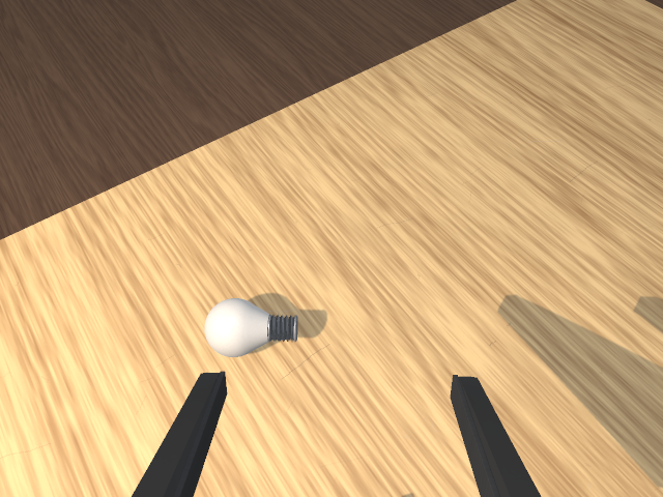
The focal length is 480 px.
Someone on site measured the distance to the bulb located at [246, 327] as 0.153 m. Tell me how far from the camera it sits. The bulb located at [246, 327] has a depth from the camera of 0.153 m.
